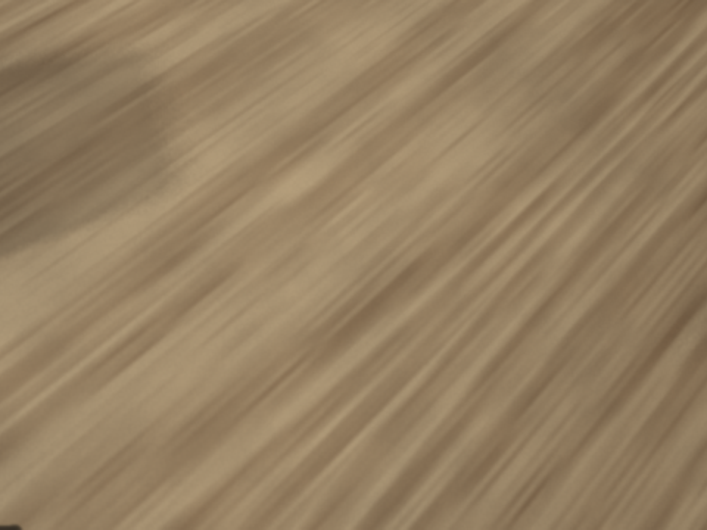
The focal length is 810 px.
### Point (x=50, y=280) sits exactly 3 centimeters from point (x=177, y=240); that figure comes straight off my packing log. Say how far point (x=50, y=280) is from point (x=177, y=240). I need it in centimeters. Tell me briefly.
Straight line: 3 centimeters.

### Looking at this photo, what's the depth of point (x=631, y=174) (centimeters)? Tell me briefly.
It's 23 centimeters away.

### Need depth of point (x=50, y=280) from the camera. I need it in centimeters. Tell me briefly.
Depth: 18 centimeters.

